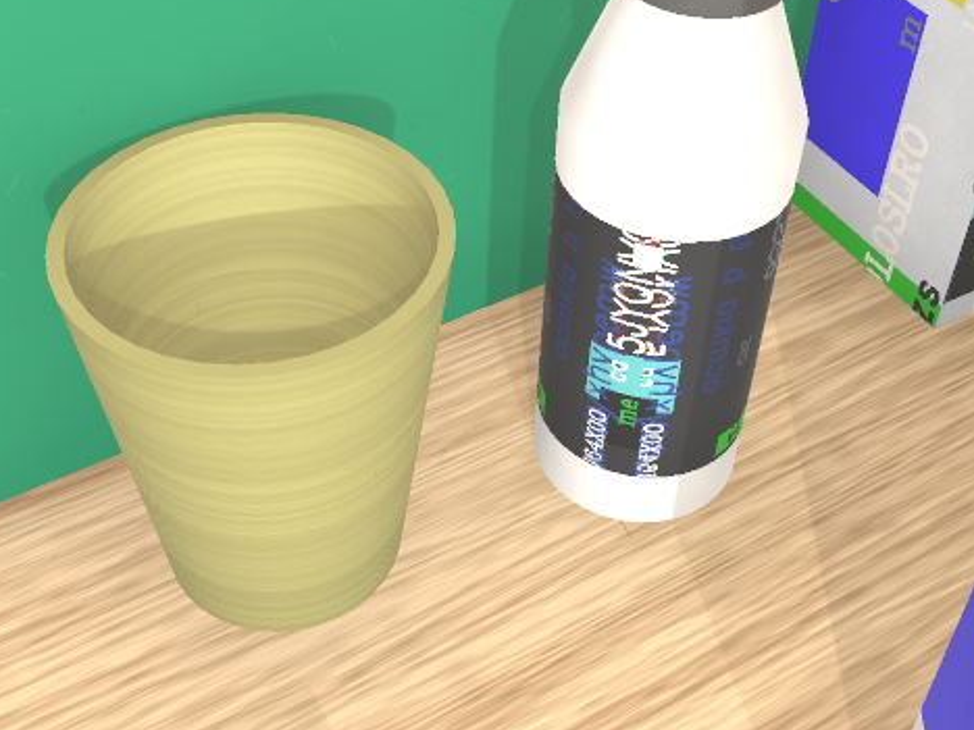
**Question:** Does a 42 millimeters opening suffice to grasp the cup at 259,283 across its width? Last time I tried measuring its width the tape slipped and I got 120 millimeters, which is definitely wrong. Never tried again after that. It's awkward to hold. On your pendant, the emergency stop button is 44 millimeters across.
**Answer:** no

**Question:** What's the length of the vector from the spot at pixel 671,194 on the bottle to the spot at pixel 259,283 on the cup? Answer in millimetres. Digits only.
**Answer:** 91

